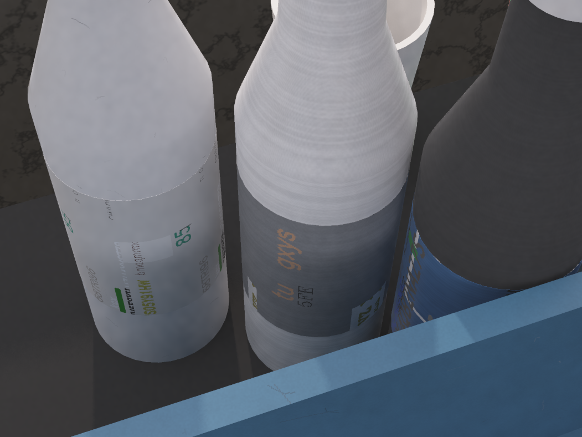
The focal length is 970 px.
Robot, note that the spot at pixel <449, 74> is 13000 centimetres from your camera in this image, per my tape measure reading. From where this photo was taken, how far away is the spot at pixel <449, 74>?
Roughly 94.5 centimetres. The 13000 centimetres figure must have the wrong number or unit.
